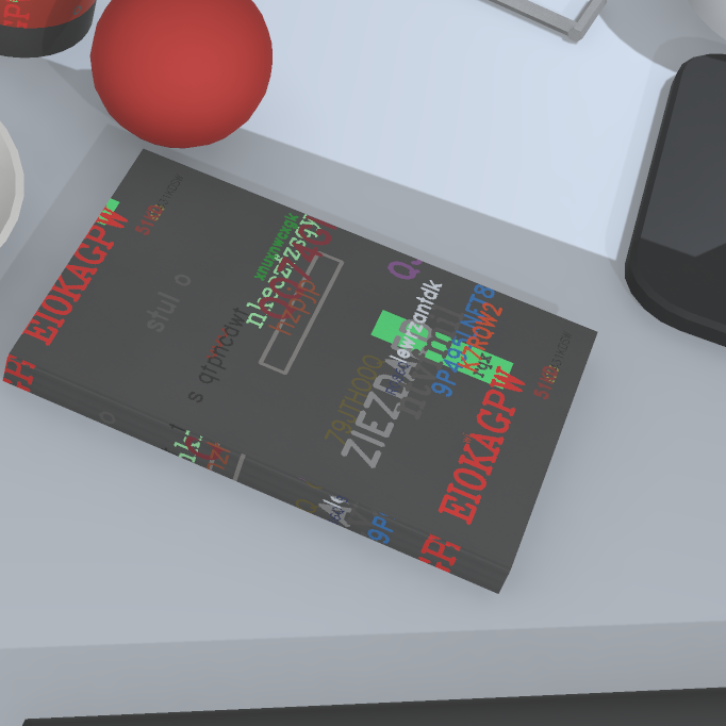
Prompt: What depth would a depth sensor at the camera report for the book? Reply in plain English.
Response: Looks like 72.4 centimetres.

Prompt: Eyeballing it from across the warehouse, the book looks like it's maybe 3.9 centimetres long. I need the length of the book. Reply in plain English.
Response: It's about 17.8 centimetres long.

